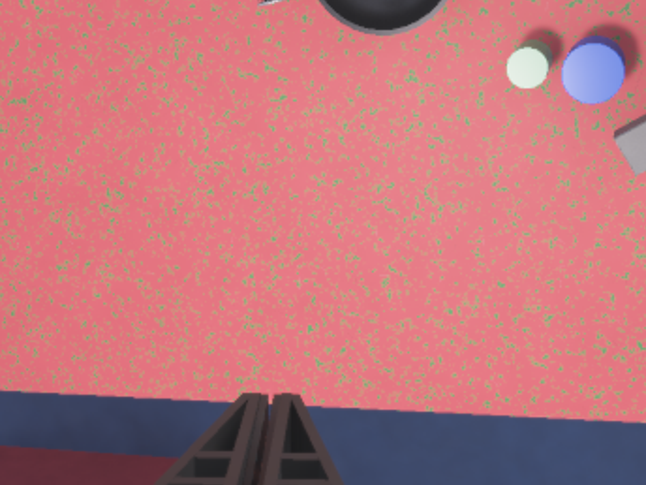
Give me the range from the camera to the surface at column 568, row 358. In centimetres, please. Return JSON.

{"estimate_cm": 58.4}

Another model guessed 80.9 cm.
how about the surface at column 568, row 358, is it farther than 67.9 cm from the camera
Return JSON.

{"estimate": false}

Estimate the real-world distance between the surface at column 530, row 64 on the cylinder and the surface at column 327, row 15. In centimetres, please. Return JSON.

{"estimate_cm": 12.6}

